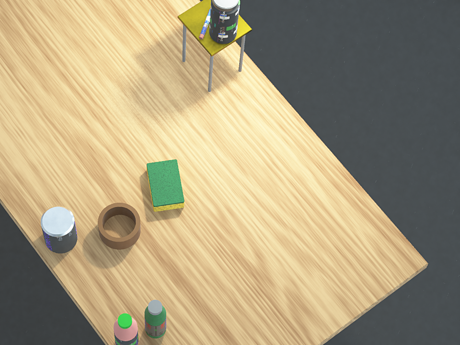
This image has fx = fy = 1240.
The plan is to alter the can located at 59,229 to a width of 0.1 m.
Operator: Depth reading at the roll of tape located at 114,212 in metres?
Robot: 2.84
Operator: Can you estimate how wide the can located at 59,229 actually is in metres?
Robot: 0.07
